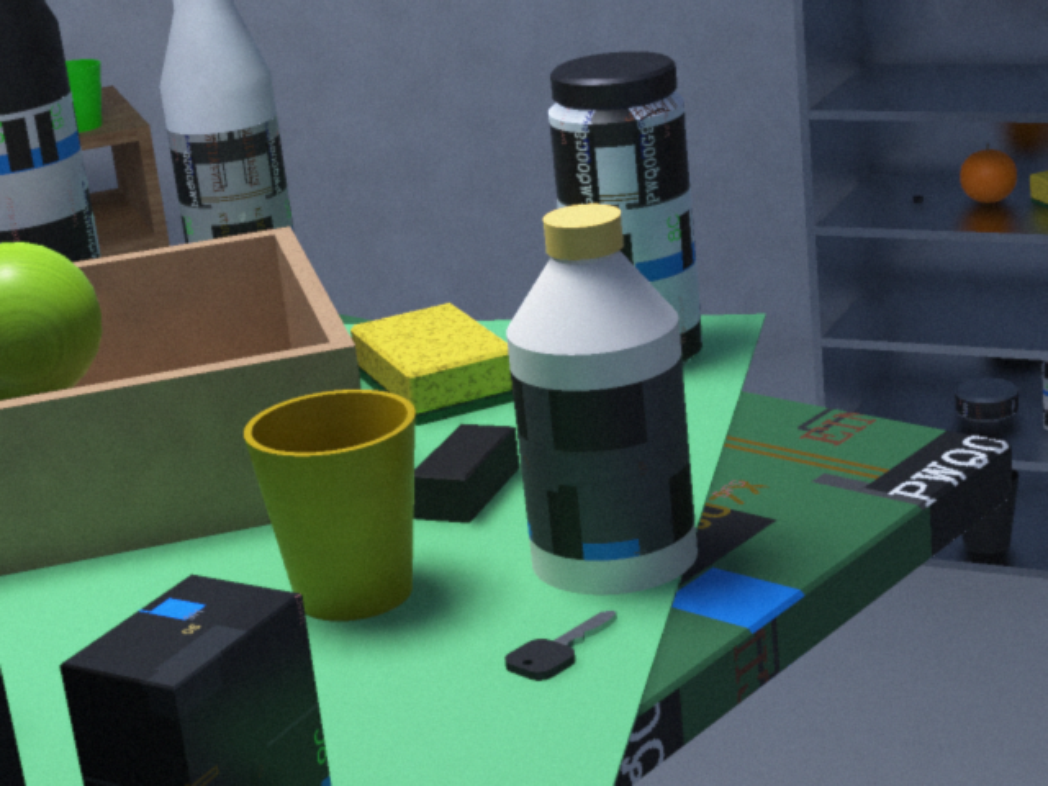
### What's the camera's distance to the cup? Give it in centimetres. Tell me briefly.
Close to 83.1 cm.

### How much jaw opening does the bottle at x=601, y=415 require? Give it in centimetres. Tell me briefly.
Close to 6.6 cm.

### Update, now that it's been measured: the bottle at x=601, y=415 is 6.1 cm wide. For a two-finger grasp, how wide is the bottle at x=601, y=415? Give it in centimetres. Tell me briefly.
6.1 cm

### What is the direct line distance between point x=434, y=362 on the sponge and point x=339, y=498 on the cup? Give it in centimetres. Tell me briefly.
Straight line: 20.5 cm.

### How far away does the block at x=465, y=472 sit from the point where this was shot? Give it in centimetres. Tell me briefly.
85.4 cm from the camera.

